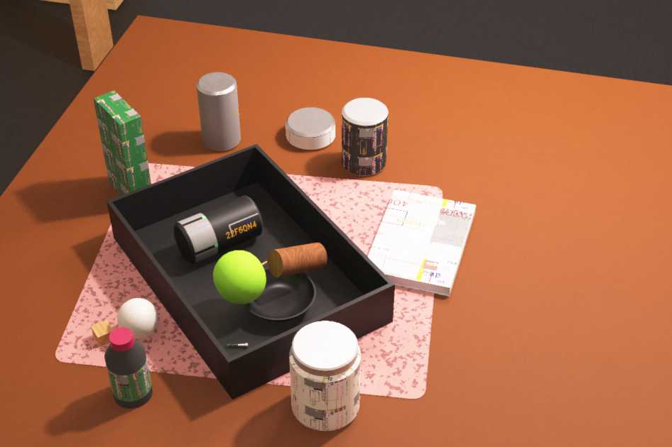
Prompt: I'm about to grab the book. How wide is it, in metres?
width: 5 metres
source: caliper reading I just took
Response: Roughly 0.13 metres. The 5 metres figure must have the wrong number or unit.

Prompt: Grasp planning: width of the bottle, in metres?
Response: 0.05 metres.

